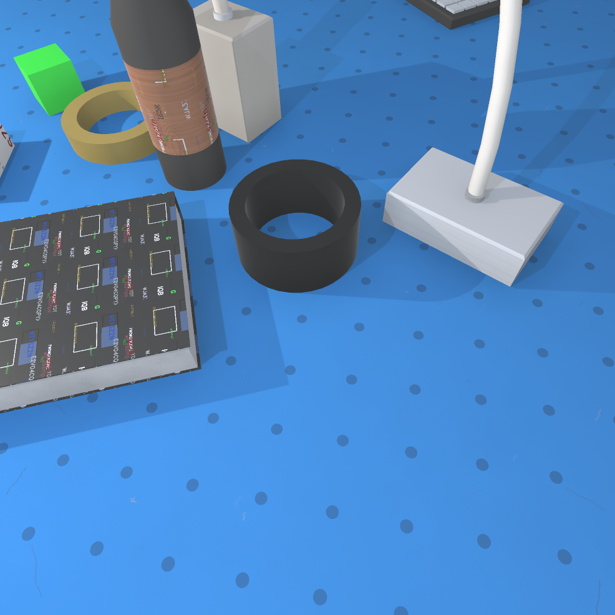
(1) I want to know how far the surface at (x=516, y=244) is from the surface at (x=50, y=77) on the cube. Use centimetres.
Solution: approximately 48.6 centimetres
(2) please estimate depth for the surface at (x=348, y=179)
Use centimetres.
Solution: approximately 36.8 centimetres
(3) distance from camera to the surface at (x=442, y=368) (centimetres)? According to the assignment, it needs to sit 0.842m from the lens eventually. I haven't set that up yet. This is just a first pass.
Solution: approximately 32.6 centimetres
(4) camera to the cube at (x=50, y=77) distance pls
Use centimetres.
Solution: approximately 48.7 centimetres
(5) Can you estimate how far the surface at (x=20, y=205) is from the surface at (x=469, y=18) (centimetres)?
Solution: approximately 56.5 centimetres
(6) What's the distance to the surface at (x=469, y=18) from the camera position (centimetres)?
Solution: approximately 59 centimetres
